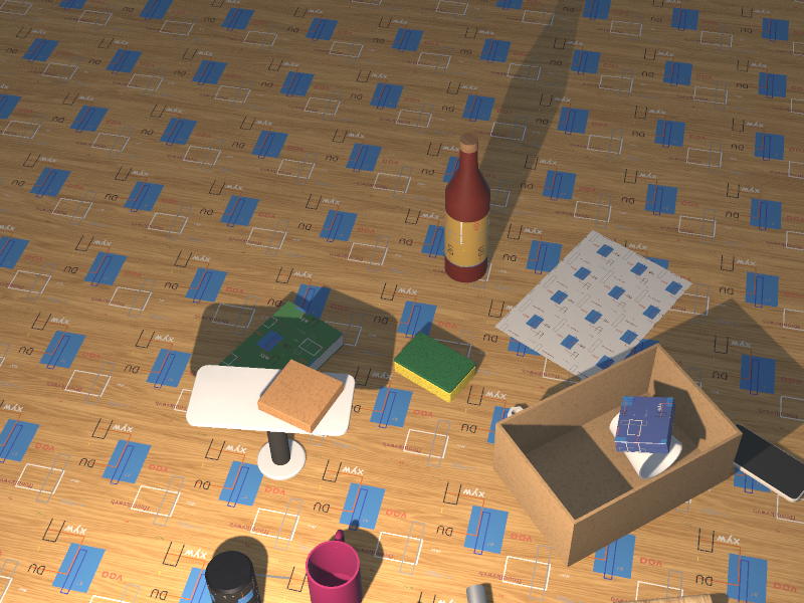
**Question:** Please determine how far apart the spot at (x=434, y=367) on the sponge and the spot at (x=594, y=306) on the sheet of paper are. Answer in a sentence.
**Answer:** A straight line from the spot at (x=434, y=367) on the sponge to the spot at (x=594, y=306) on the sheet of paper would be 1.1 feet long.

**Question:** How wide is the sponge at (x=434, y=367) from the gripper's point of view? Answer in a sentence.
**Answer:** Edge to edge, the sponge at (x=434, y=367) spans 0.3 feet.

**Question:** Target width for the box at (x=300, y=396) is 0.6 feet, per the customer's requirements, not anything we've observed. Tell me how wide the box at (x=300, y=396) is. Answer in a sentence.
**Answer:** Measured across, the box at (x=300, y=396) comes to 0.3 feet.

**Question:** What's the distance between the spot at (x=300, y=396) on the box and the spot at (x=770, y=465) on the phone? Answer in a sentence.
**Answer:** A straight line from the spot at (x=300, y=396) on the box to the spot at (x=770, y=465) on the phone would be 2.4 feet long.

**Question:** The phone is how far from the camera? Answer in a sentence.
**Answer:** The camera is separated from the phone by 6.2 feet.

